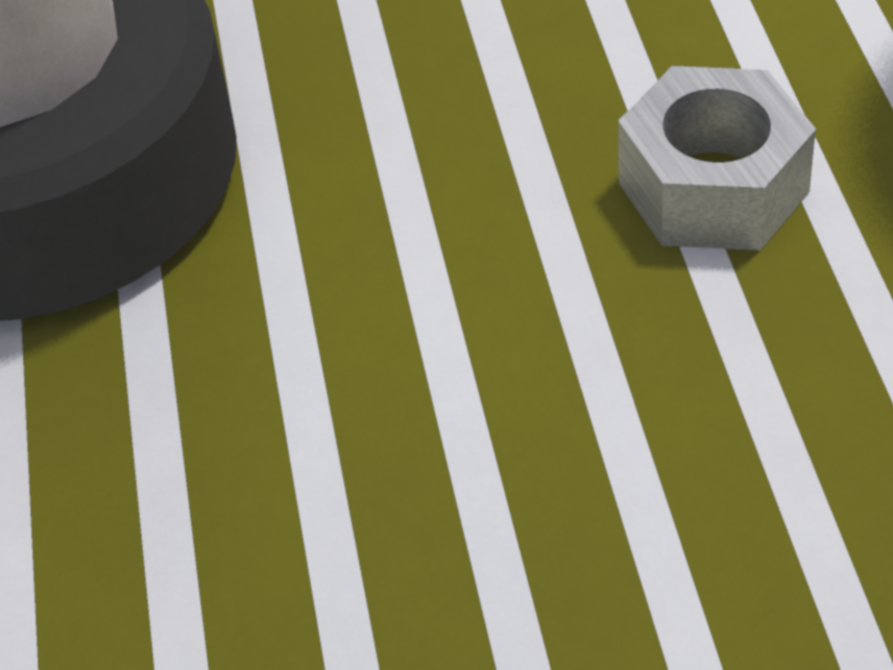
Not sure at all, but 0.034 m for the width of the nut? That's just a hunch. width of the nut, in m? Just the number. 0.037
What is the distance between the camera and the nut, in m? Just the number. 0.362
